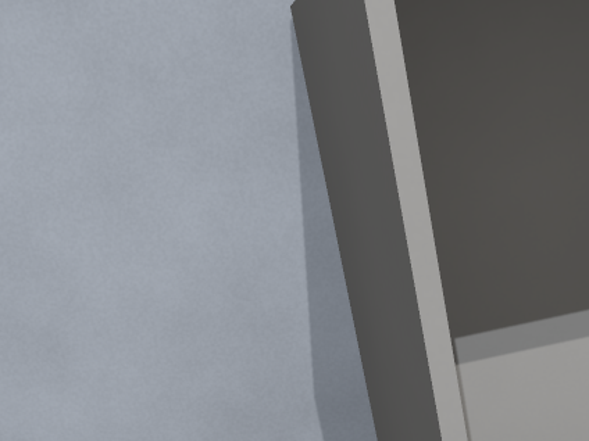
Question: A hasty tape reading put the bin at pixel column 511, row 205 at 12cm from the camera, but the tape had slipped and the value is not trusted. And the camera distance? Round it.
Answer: It's roughly 13cm from the lens.

